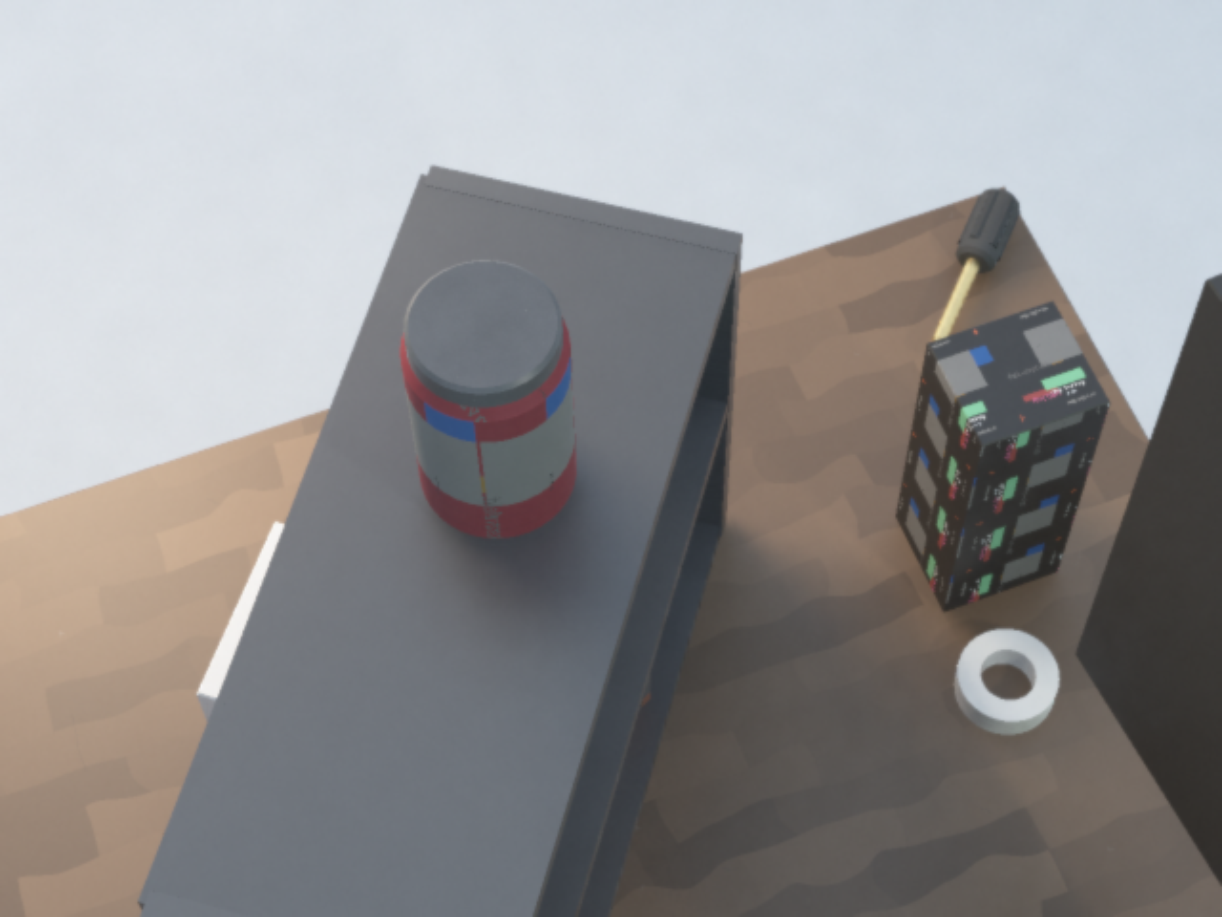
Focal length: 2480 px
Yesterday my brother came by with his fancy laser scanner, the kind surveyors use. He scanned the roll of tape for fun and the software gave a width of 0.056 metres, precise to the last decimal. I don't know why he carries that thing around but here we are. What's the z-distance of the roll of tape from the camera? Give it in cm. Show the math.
Physical span: about 5.6 cm, as given
Opposite edges: (959, 666), (1053, 697)
Span in pixels = sqrt((1053 - 959)^2 + (697 - 666)^2) = 99 px
Distance = focal length * physical span / span in pixels = 2480 * 5.6 / 99 = 140.3 cm
